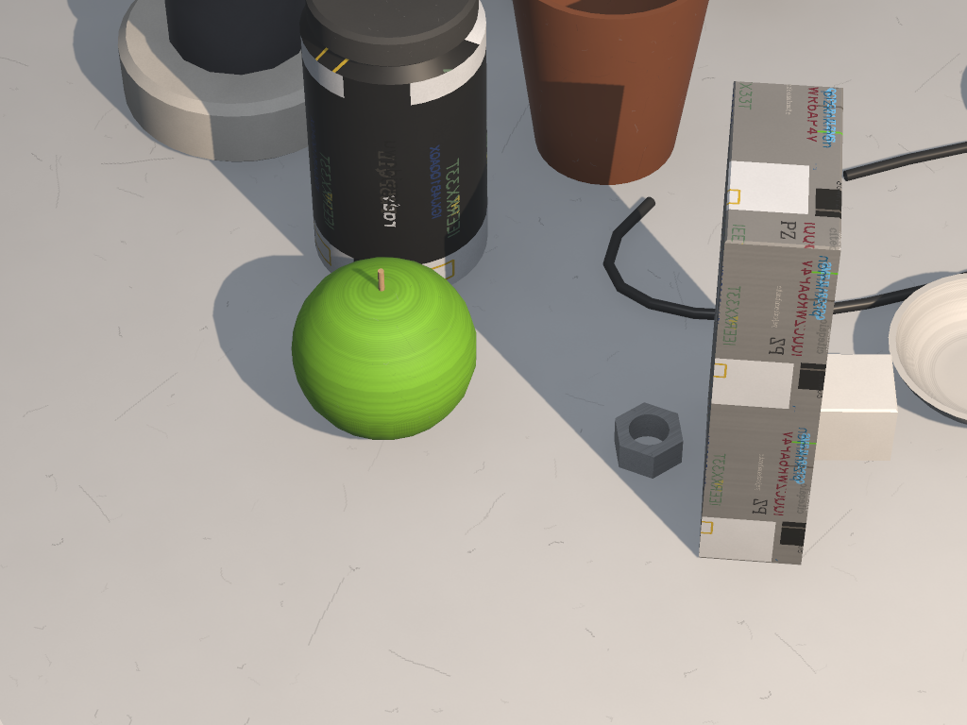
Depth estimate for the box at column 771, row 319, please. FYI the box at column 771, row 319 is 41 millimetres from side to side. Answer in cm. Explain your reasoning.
Real size = 4.1 cm (from the question)
Edges: (715, 318), (830, 327)
Size in the image = sqrt((830 - 715)^2 + (327 - 318)^2) = 115 px
Focal length ≈ 2750 px
Distance = focal length * real size / size in the image = 2750 * 4.1 / 115 = 98.0 cm
